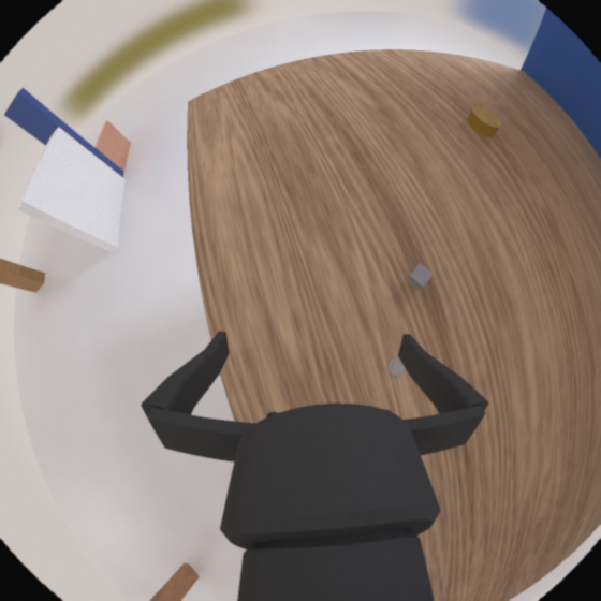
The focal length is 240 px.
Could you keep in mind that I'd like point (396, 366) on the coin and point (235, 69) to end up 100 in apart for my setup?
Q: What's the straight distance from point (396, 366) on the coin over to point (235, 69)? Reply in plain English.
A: The straight-line distance between point (396, 366) on the coin and point (235, 69) is 111.3 in.
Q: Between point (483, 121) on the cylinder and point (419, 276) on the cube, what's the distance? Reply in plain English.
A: The Euclidean distance from point (483, 121) on the cylinder to point (419, 276) on the cube measures 12.3 in.
